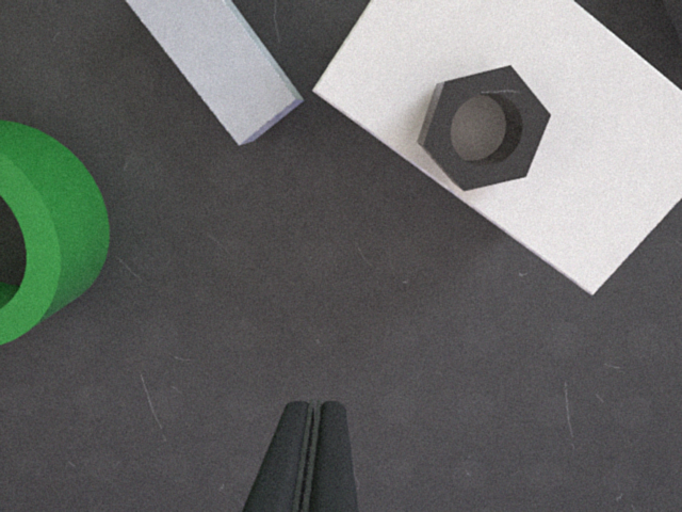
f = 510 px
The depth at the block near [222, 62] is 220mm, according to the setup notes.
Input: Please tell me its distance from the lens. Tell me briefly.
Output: The camera is 220mm from the block near [222, 62].
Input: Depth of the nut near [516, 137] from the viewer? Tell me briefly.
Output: 151mm from the camera.
